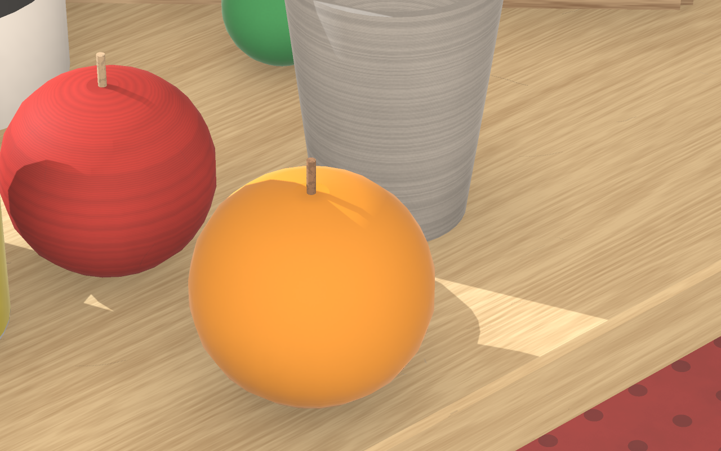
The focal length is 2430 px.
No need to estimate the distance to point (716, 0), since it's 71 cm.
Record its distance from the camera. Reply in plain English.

It's 71 cm.

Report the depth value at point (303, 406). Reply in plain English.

54.2 cm.

